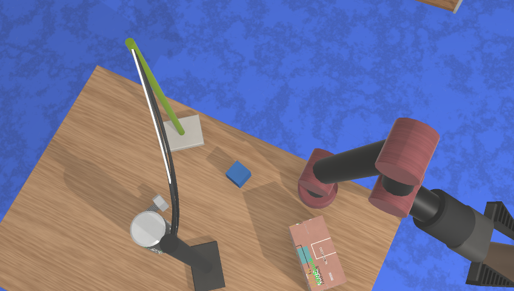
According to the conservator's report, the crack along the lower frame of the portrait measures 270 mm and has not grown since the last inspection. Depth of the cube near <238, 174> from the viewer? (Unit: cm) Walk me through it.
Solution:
Real span ≈ 4.2 cm
Edge pixels: (230, 167), (246, 181)
Apparent span = √((246 − 230)² + (181 − 167)²) = 21 px
Focal length ≈ 570 px
Distance from the camera = focal length × real span ÷ apparent span = 570 × 4.2 ÷ 21 = 114.0 cm
